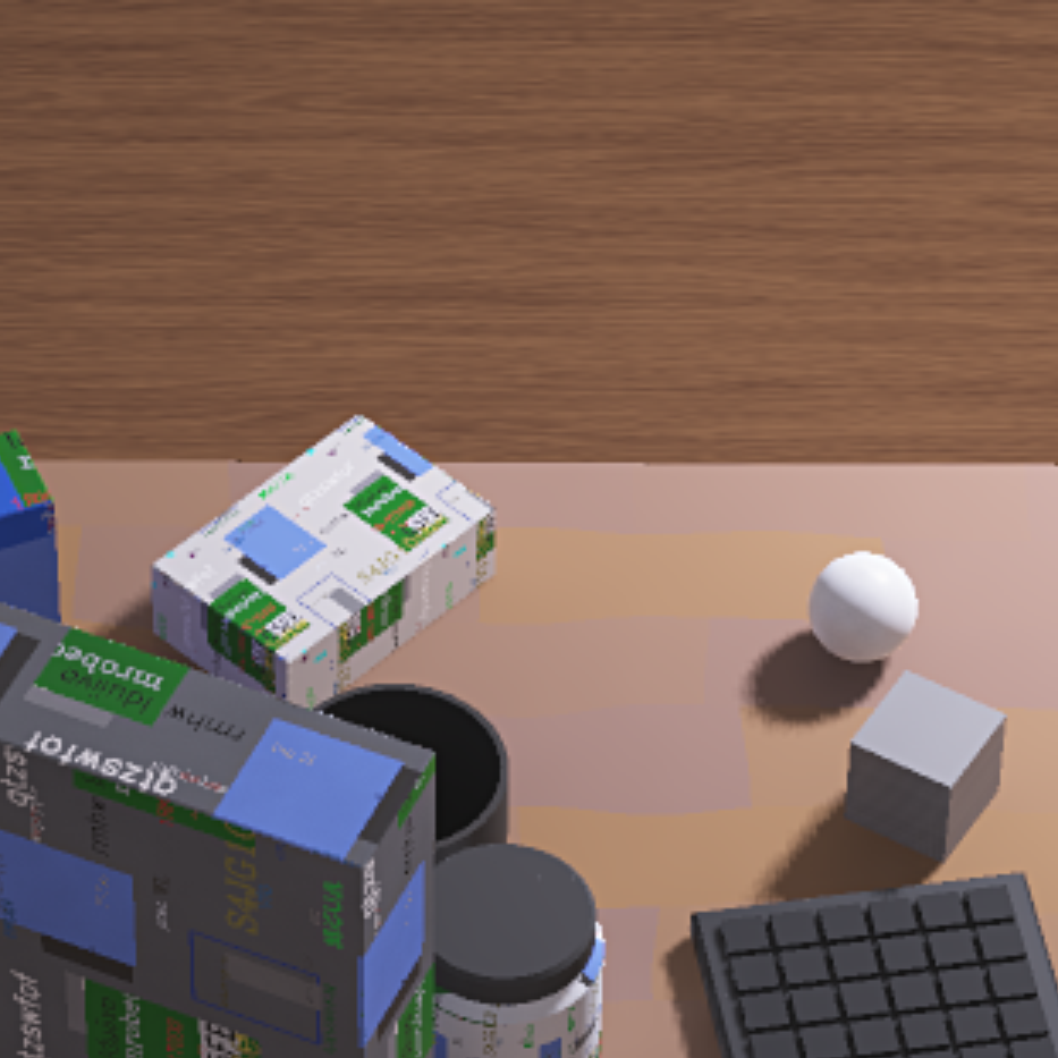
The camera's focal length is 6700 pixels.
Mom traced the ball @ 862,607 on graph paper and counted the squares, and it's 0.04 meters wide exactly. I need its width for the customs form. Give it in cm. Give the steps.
Actual size = 4.0 cm (from the question)
Answer: 4.0 cm
